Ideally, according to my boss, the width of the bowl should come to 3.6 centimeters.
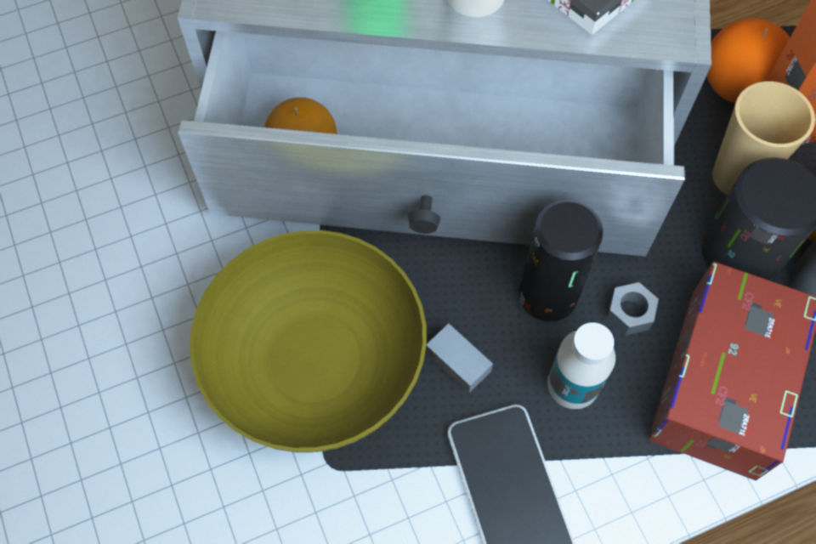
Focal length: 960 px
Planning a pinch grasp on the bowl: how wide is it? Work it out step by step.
Depth ≈ 78.9 cm
Endpoints: (189, 341), (426, 341)
Size in the image = 426 - 189 = 237 px
Real size = depth · size in the image / focal length = 78.9 · 237 / 960 = 19.5 cm
